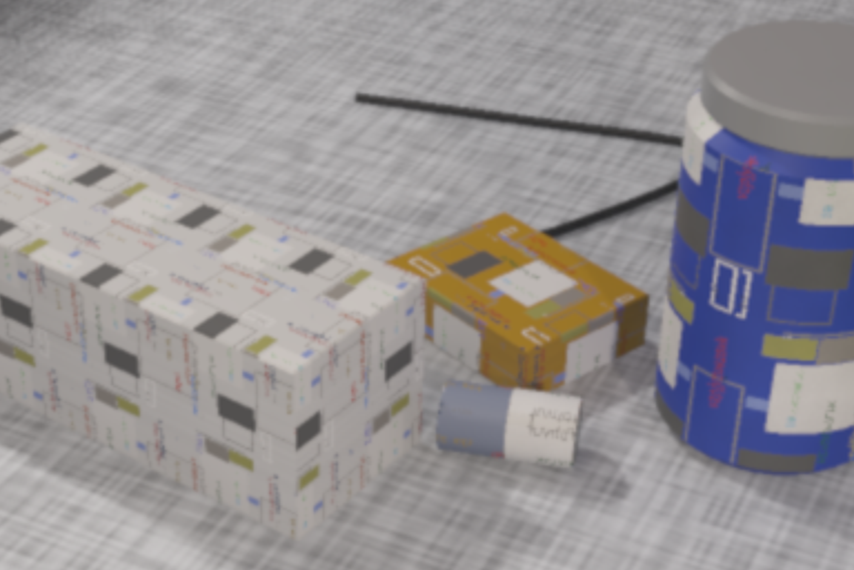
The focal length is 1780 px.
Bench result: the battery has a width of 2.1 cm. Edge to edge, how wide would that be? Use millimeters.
21 millimeters wide.

